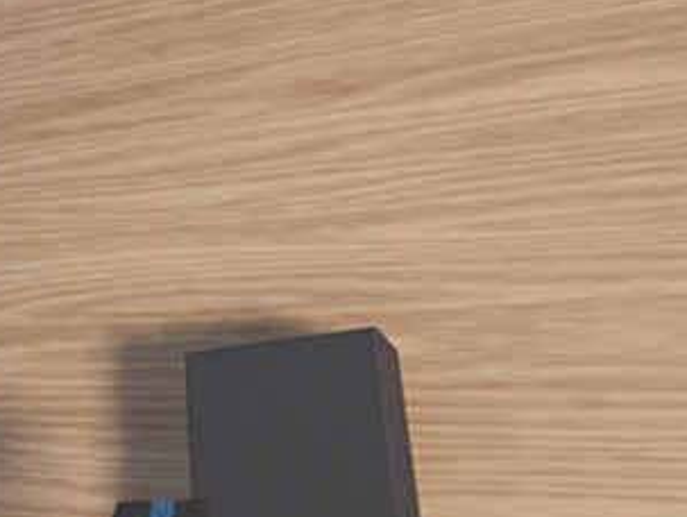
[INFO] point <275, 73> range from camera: 26 cm
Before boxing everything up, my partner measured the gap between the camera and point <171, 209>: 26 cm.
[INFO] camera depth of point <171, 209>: 26 cm
